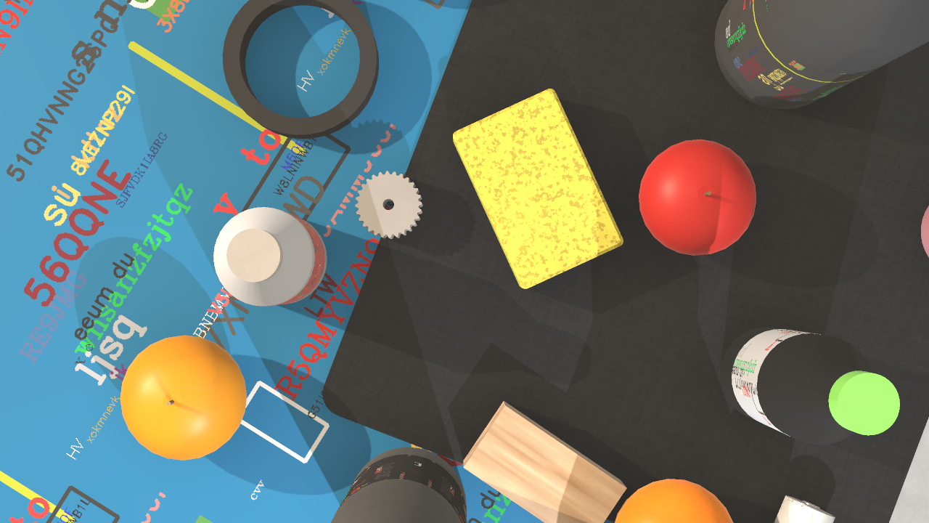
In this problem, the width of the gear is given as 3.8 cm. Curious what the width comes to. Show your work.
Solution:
Actual size ≈ 3.8 cm, as given
So the width is 3.8 cm.
